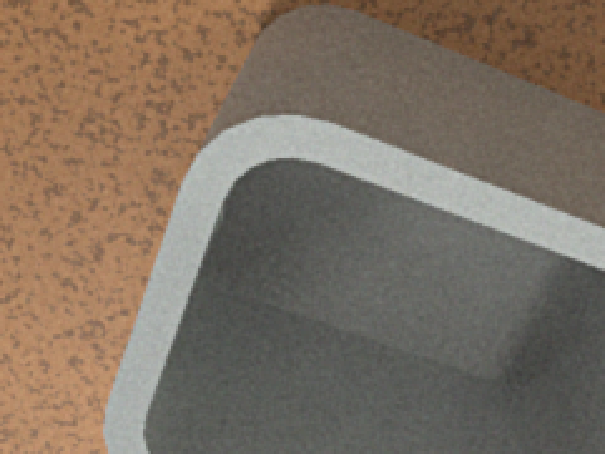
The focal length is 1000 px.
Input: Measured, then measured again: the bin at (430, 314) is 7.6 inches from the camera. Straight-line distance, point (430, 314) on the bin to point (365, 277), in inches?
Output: 0.6 inches
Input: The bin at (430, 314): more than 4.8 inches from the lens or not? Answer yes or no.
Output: yes
